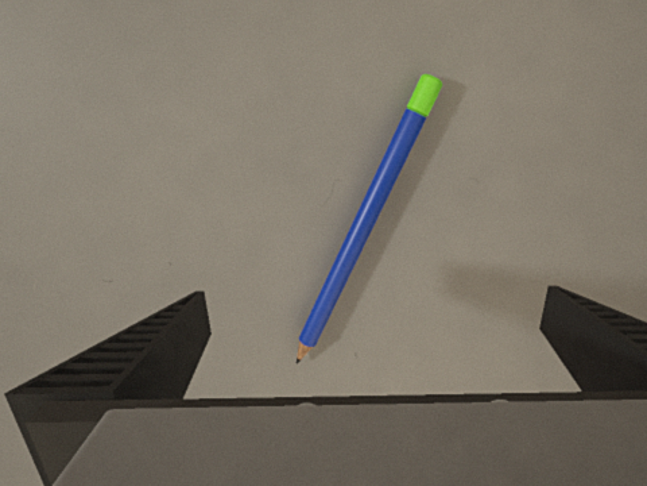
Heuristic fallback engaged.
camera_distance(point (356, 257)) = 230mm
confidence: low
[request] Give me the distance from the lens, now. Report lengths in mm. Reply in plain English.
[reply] Close to 174mm.
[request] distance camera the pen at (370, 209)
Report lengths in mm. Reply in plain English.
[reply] That's 166mm.
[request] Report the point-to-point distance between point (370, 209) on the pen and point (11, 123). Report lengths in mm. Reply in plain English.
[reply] ~150mm
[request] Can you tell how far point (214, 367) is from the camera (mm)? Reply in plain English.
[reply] 205mm.
